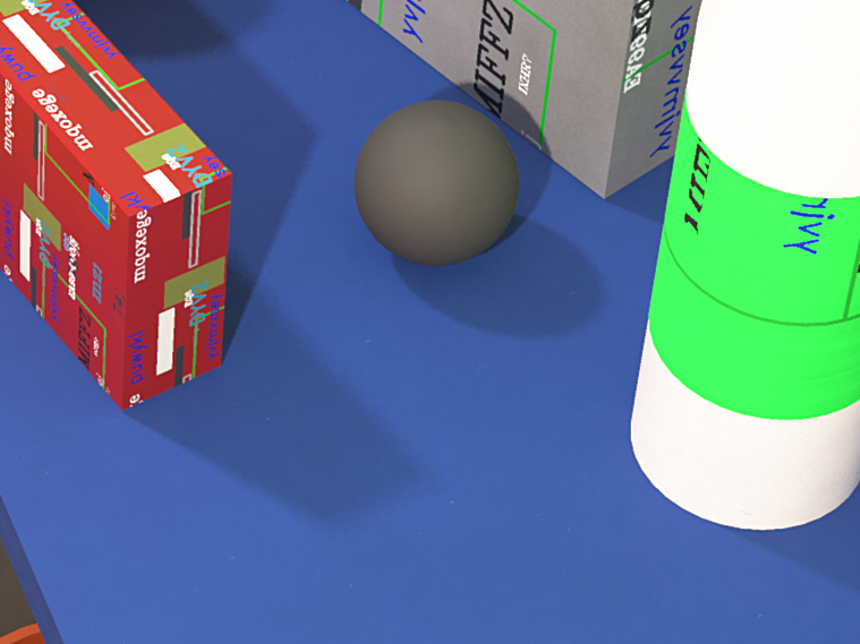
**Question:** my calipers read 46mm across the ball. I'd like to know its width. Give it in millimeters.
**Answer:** 46mm

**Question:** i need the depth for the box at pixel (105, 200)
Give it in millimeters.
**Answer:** around 1053mm

